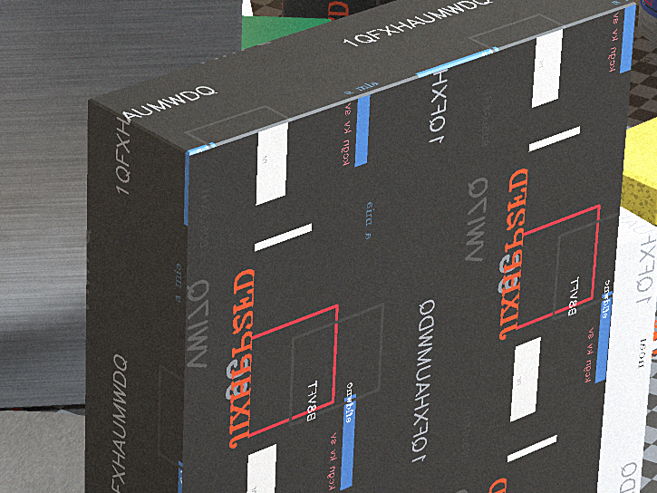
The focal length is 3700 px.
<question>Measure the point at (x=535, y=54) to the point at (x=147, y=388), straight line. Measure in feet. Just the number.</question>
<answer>0.6</answer>
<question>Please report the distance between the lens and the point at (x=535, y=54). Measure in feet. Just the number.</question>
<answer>4.4</answer>
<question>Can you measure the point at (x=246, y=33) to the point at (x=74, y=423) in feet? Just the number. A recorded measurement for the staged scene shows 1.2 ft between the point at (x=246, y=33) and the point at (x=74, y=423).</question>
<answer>1.2</answer>
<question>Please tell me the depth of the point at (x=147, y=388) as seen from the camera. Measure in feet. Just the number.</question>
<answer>4.2</answer>
